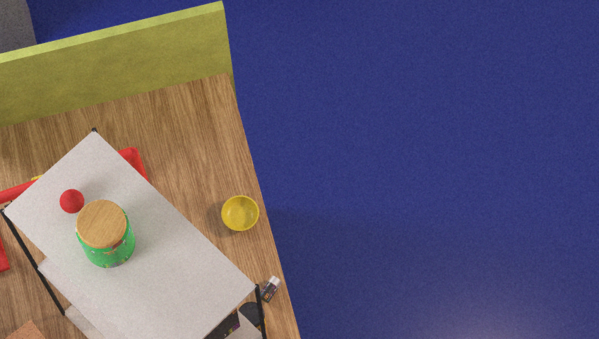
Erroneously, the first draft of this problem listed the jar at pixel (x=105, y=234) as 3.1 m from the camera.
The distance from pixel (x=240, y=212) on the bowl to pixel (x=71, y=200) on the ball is 0.71 m.
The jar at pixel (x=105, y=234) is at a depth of 2.25 m.
